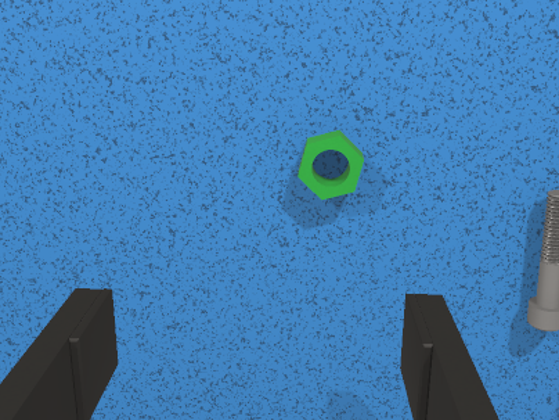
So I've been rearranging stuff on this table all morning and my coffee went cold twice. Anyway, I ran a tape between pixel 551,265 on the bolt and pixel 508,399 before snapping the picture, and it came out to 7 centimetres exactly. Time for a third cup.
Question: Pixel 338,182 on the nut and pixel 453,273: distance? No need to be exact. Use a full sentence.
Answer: From pixel 338,182 on the nut to pixel 453,273 it is 6 centimetres.

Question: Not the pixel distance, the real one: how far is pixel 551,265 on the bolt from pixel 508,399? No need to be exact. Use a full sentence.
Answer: In the real scene, pixel 551,265 on the bolt and pixel 508,399 are separated by 7 centimetres, point to point.

